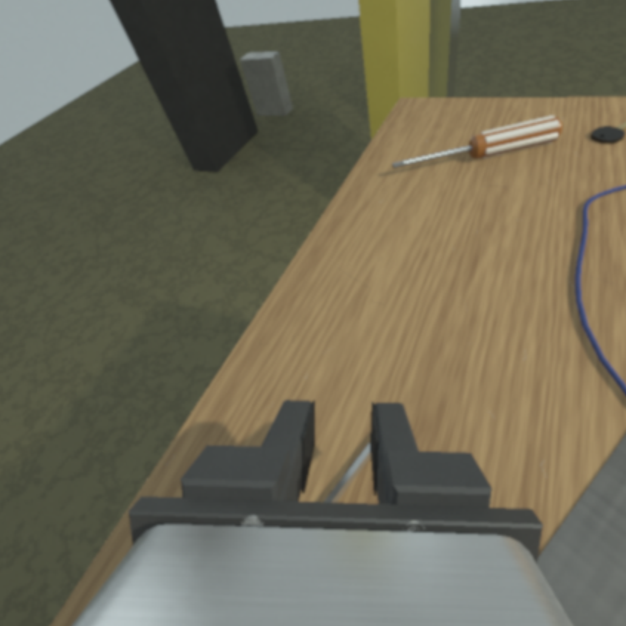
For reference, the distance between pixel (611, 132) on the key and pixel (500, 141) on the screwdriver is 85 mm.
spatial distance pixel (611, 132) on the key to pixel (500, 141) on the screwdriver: 85 mm.
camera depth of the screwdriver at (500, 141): 280 mm.
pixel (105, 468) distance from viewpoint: 1160 mm.
